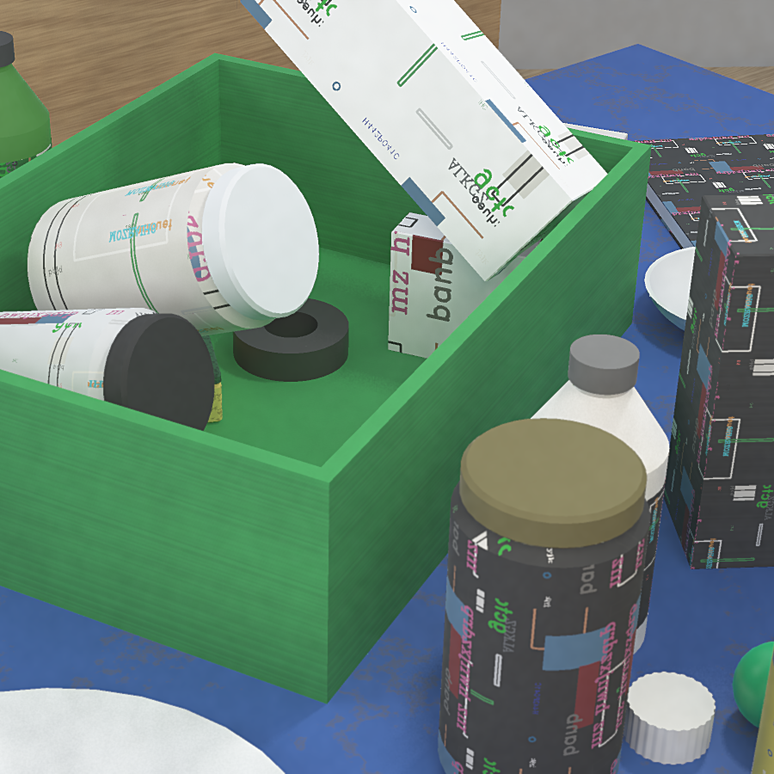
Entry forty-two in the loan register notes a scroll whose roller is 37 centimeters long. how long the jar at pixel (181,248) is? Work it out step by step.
Depth ≈ 92.6 cm
Opposite edges: (29, 280), (316, 233)
Size in pixels = sqrt((316 - 29)^2 + (280 - 233)^2) = 291 px
Focal length ≈ 1750 px
True size = depth * size in pixels / focal length = 92.6 * 291 / 1750 = 15.4 cm
